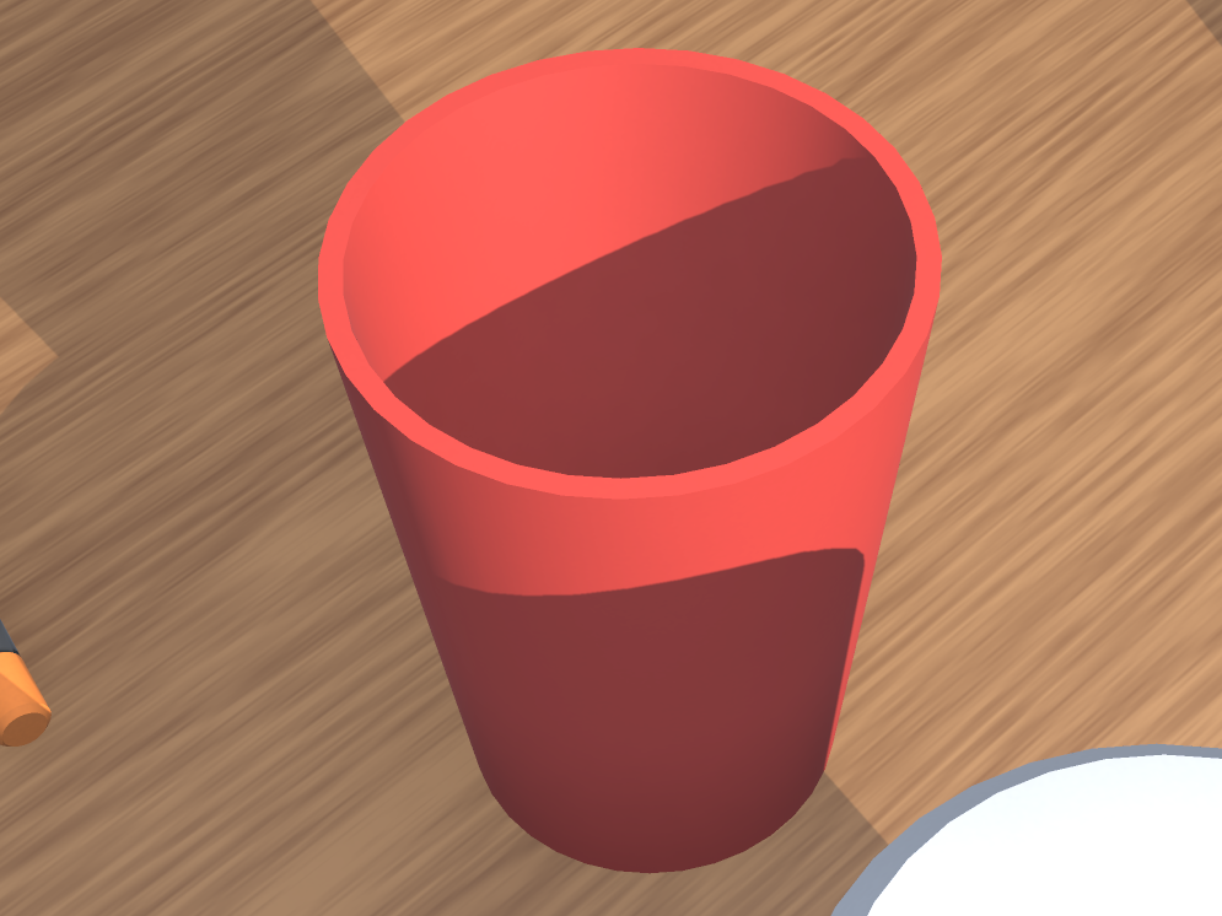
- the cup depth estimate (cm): 40.2
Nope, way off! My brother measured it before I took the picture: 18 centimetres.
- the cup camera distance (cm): 18
